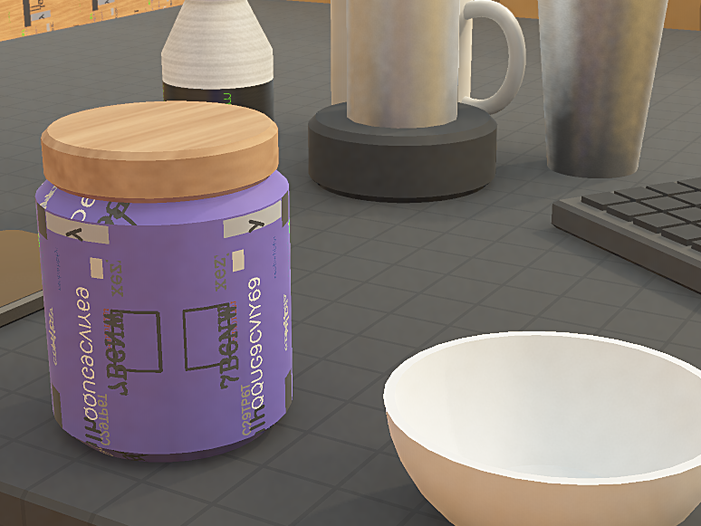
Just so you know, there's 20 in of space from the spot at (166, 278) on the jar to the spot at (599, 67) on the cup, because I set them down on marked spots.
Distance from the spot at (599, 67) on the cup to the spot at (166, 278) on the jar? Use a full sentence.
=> The segment joining the spot at (166, 278) on the jar and the spot at (599, 67) on the cup has a length of 20 in.
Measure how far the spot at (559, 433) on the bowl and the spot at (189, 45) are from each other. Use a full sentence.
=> Between the spot at (559, 433) on the bowl and the spot at (189, 45), the distance is 14.1 in.
